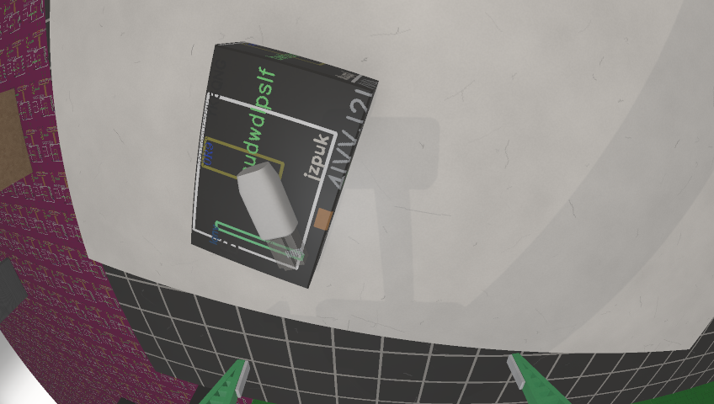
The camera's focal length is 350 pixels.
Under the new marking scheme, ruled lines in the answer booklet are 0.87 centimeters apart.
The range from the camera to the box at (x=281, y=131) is 12.2 centimeters.
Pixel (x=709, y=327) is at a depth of 17.3 centimeters.
